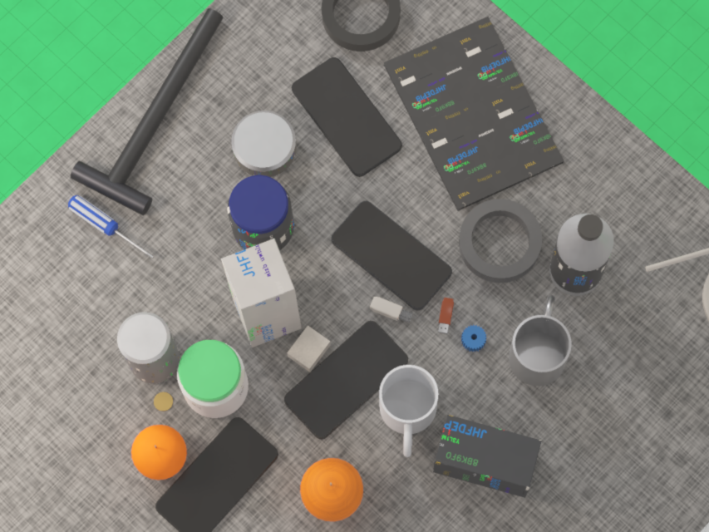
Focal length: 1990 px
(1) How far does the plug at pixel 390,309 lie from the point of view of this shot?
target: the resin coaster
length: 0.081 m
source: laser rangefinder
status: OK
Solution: 2.58 m
